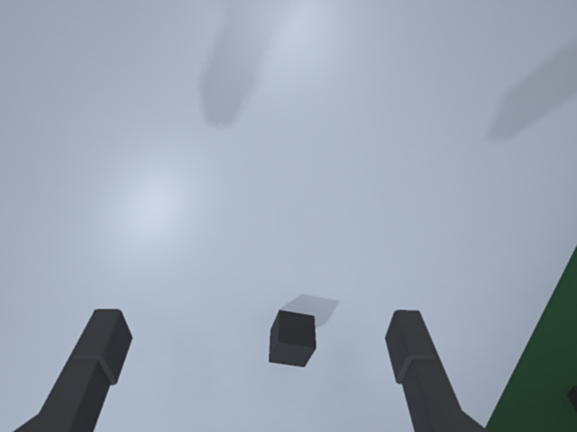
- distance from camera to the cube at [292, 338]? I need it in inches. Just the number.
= 8.5
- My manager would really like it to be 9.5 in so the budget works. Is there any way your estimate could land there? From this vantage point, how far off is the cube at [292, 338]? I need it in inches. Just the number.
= 8.5
